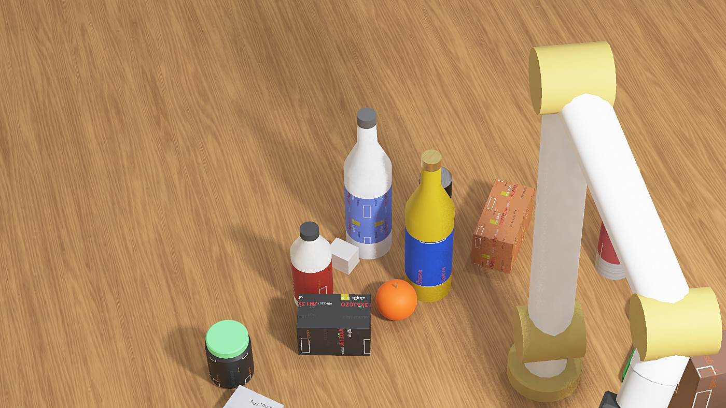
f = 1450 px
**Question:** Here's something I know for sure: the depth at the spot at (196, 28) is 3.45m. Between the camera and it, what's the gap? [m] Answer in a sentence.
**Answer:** Along the camera's viewing axis, the spot at (196, 28) is 3.45m out.

